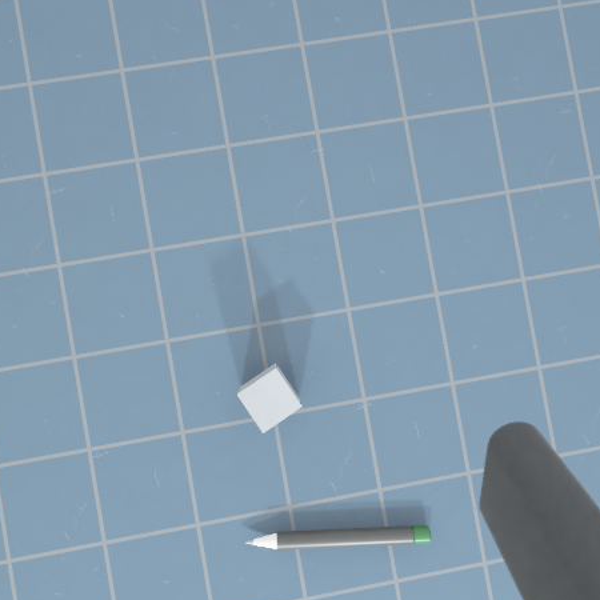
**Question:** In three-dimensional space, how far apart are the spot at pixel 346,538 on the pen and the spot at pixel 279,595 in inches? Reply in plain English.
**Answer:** I'd say 2.1 inches.

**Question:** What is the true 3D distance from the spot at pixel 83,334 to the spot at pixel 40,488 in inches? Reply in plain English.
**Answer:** approx 3.6 inches

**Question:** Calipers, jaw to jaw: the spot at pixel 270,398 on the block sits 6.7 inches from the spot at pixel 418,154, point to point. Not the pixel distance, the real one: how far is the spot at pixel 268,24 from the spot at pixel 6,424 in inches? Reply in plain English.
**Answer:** 11 inches

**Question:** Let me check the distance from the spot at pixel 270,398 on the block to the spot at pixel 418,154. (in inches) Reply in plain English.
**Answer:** It comes to 6.7 inches.

